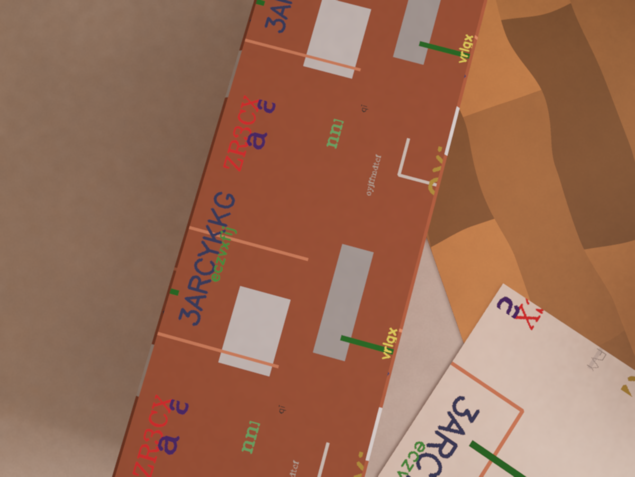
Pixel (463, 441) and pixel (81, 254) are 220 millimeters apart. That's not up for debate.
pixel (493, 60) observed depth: 491 millimeters
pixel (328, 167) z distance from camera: 270 millimeters
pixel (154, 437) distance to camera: 259 millimeters
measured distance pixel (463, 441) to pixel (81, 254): 220 millimeters
